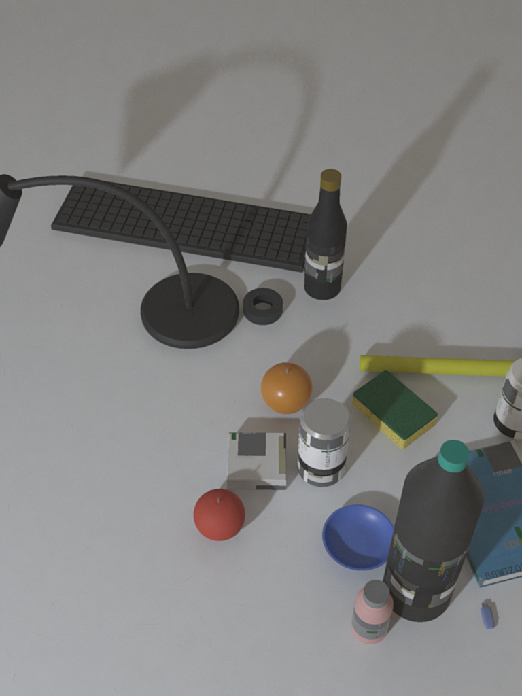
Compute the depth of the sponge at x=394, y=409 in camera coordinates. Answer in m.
1.4 metres.
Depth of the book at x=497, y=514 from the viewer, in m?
1.3 metres.
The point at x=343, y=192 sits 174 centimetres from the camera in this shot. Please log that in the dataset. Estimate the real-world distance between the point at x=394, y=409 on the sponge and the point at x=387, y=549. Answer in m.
0.21 metres.
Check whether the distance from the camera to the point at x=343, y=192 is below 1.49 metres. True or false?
False.
